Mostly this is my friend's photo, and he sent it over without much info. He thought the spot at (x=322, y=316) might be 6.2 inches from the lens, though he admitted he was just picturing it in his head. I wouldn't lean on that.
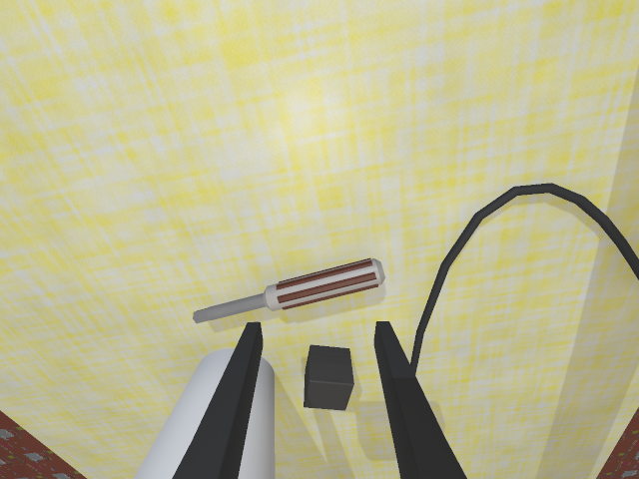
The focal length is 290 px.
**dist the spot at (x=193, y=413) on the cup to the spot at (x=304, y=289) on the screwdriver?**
Close to 3.8 inches.

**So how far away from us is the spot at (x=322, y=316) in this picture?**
It's roughly 7.8 inches from the lens.

